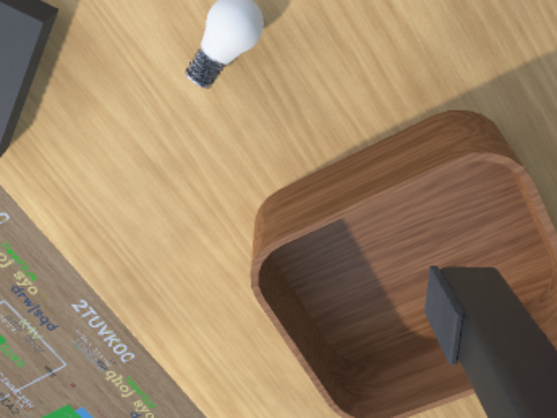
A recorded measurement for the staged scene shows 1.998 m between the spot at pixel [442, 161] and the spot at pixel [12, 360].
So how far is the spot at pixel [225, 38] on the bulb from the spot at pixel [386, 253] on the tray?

0.16 m

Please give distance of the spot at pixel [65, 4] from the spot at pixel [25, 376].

1.966 m

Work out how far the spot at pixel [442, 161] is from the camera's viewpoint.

0.341 m

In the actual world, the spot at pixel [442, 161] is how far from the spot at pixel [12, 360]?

1.998 m

